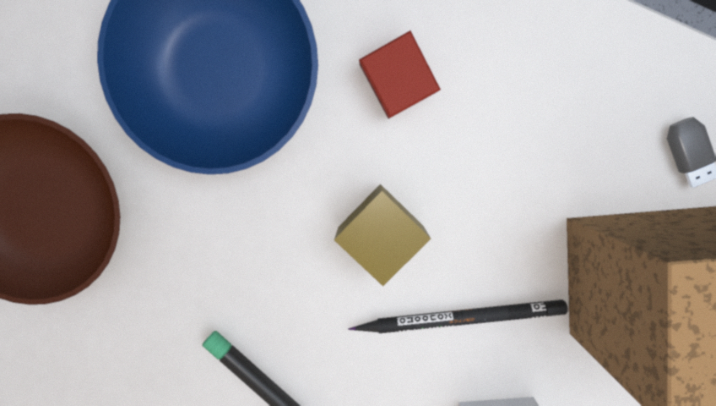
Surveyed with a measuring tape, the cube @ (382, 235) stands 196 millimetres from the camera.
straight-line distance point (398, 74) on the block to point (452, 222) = 71 millimetres
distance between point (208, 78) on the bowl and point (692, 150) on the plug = 211 millimetres
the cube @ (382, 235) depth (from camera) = 196 millimetres
